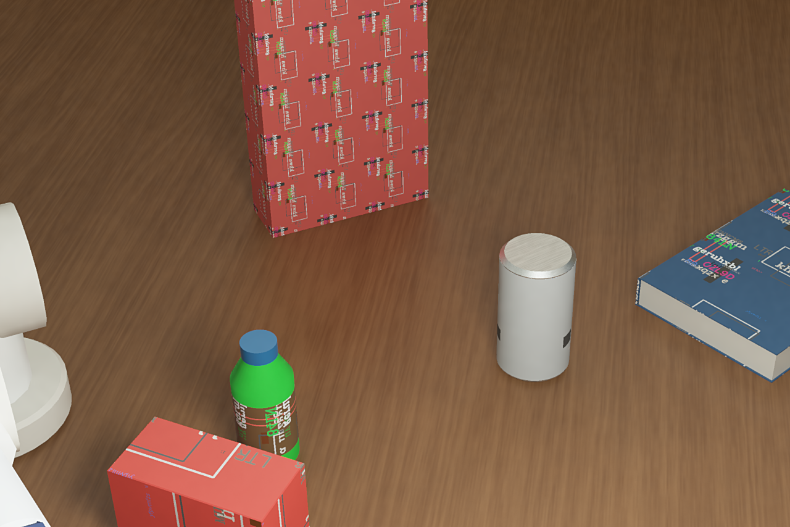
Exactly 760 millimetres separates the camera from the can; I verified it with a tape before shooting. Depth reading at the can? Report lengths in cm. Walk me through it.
Depth = 76.0 cm, as given
There's nothing to calculate: the depth is 76.0 cm.
